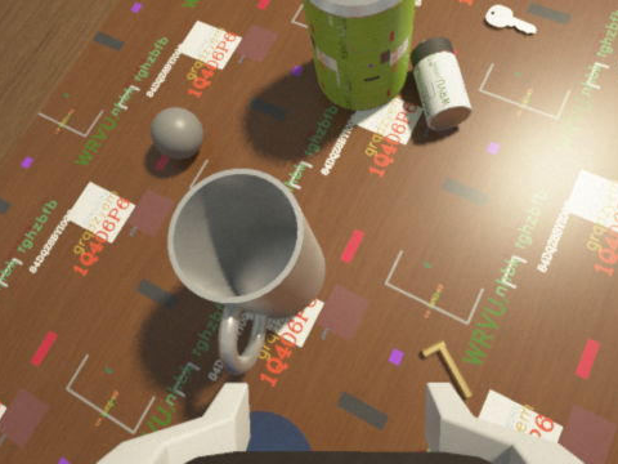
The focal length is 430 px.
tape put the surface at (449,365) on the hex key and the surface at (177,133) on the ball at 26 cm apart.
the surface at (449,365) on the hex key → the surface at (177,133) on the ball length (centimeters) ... 26
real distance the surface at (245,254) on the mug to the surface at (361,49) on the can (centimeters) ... 17
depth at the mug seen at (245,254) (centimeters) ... 33
